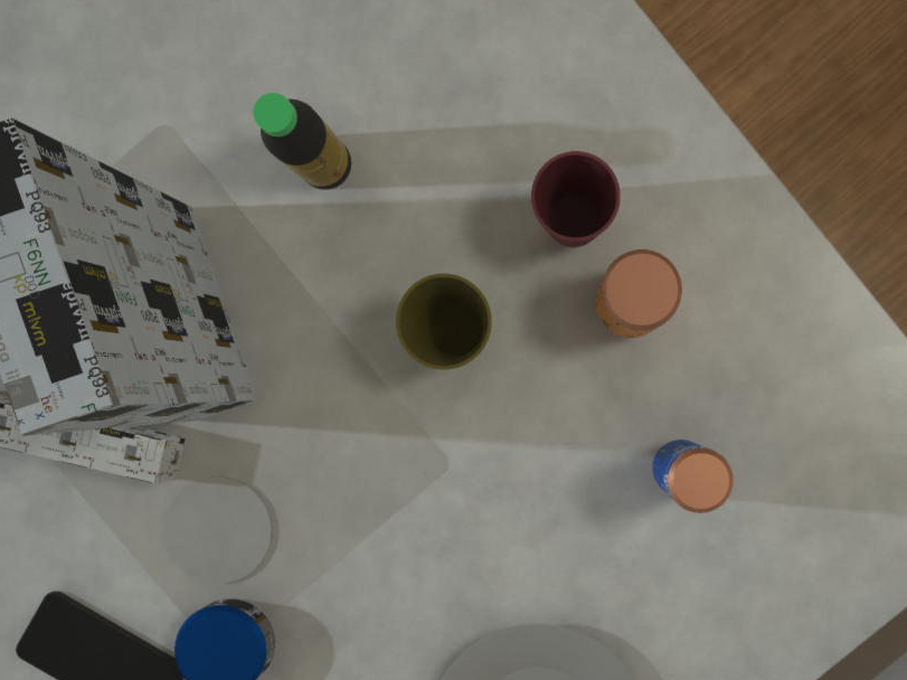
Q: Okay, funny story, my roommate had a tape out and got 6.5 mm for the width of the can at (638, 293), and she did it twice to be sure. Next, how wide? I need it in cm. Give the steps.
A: 6.5 mm can't be right, so I'll go by the picture.
Distance ≈ 76.2 cm
Opposite edges: (602, 279), (677, 309)
Size in the image = √((677 - 602)² + (309 - 279)²) = 81 px
Focal length ≈ 940 px
True size = distance × size in the image / focal length = 76.2 × 81 / 940 = 6.6 cm
